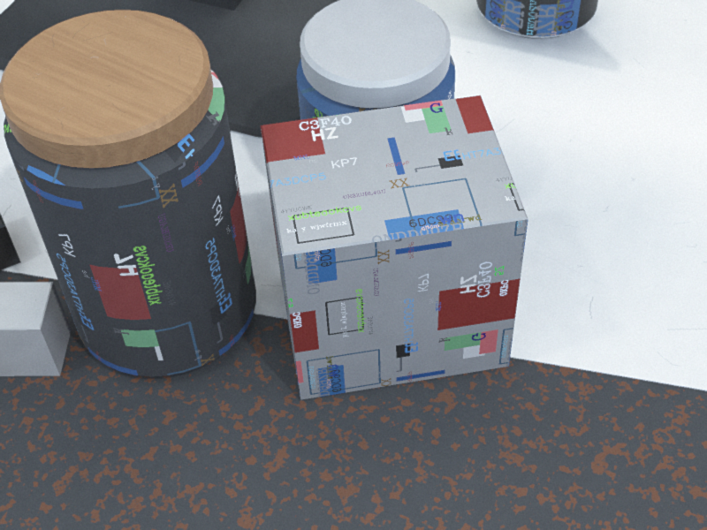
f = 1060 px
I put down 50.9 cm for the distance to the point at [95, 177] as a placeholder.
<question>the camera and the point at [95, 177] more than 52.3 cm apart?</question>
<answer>no</answer>
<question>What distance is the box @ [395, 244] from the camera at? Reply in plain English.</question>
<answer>That's 40.8 cm.</answer>
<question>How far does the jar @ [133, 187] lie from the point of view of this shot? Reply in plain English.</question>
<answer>That's 39.2 cm.</answer>
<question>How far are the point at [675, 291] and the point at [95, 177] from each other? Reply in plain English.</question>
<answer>Estimated: 28 cm.</answer>
